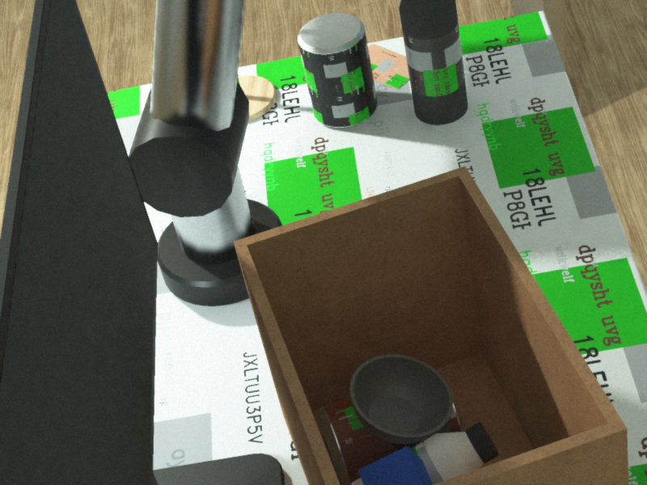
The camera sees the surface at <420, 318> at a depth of 122.8 centimeters.
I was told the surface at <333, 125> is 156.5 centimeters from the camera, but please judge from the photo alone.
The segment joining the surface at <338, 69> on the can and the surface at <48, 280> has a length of 70.6 centimeters.
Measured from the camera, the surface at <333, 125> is 155.6 centimeters away.
